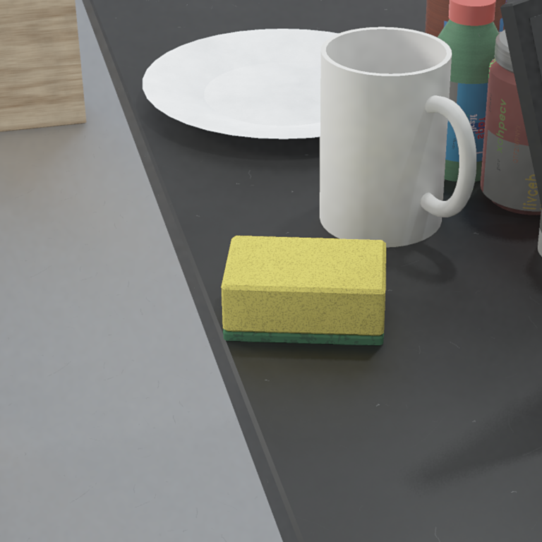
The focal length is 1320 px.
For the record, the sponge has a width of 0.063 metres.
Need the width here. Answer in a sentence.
The span of the sponge from edge to edge is 0.063 metres.
